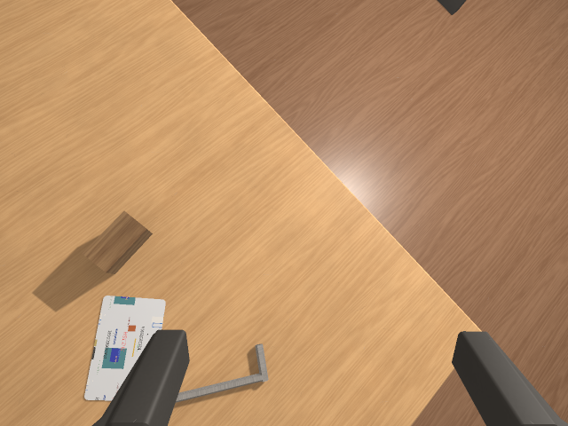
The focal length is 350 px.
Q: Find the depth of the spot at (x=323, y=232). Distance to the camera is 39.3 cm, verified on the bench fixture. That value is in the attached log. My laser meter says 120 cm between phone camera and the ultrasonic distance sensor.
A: 39.3 cm
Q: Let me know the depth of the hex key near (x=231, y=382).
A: Around 33.8 cm
